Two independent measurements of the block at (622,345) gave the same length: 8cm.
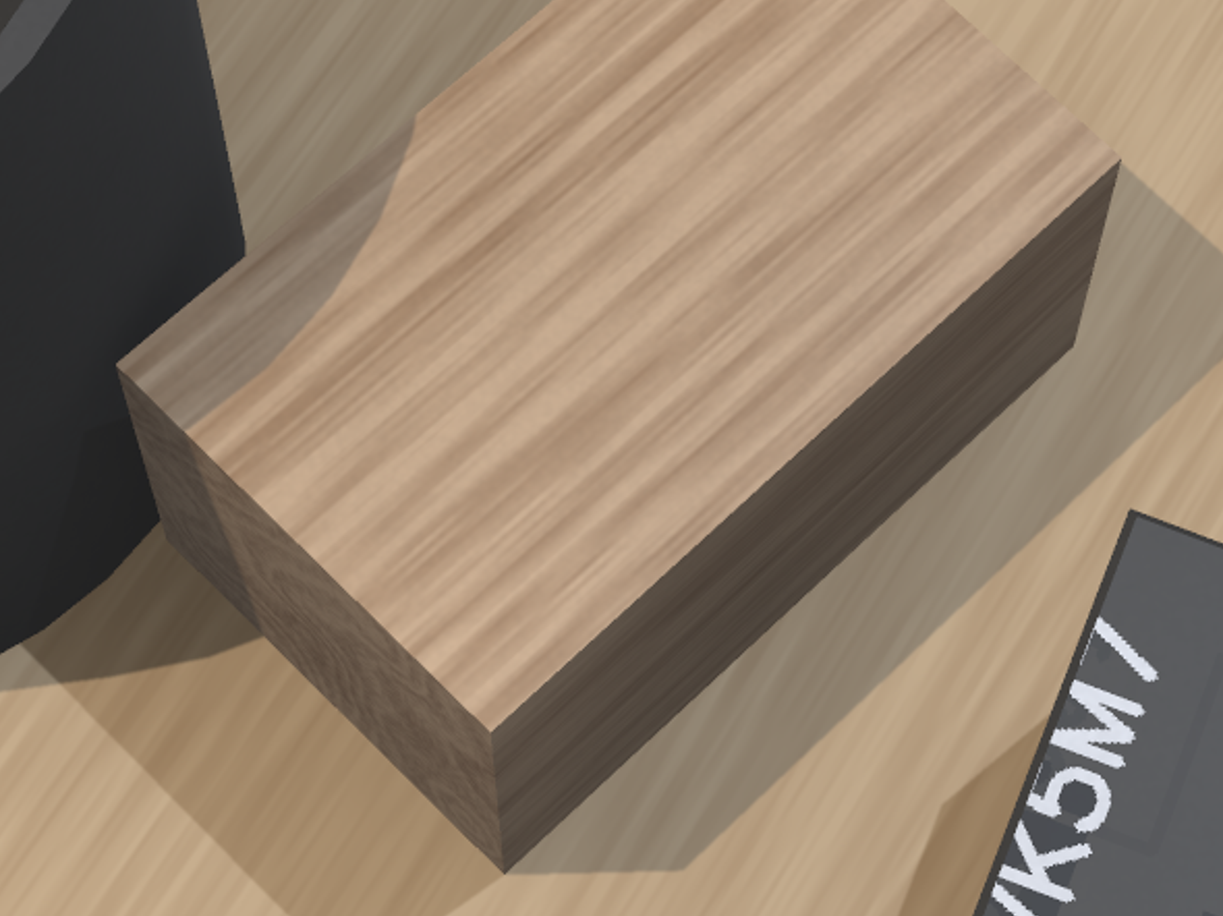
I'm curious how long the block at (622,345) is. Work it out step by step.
True span ≈ 8.0 cm (as stated)
Answer: 8.0 cm
